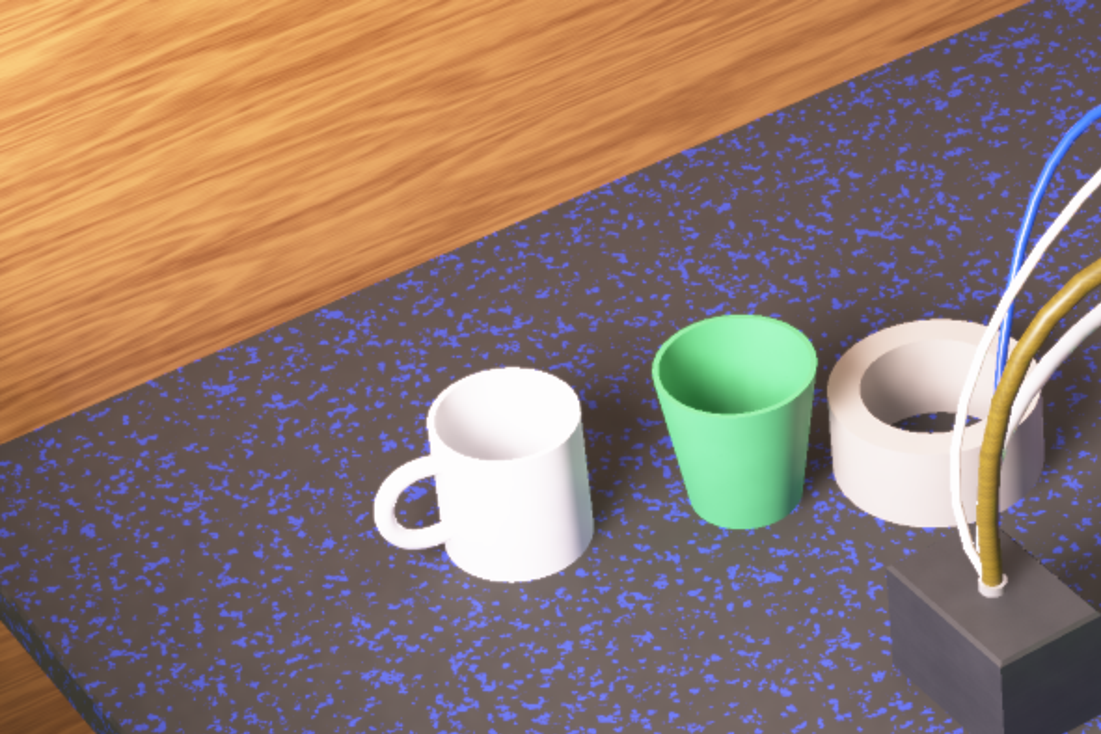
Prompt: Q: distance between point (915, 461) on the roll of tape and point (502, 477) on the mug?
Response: 0.21 m

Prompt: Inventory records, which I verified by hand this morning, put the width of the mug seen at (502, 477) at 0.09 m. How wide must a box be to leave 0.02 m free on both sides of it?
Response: 0.13 m

